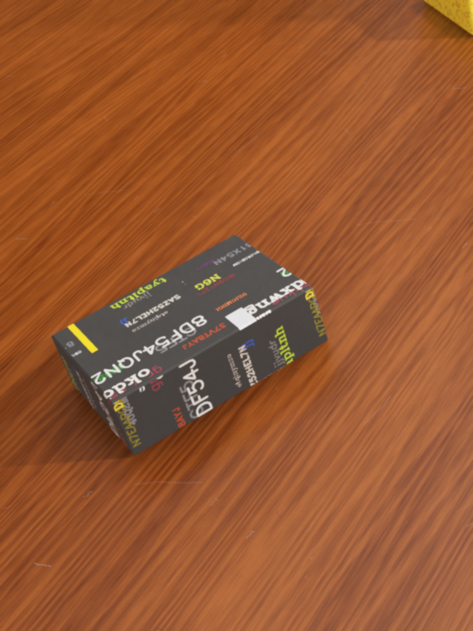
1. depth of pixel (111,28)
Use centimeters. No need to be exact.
95
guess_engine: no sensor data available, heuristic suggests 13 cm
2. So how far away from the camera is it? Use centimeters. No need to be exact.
95
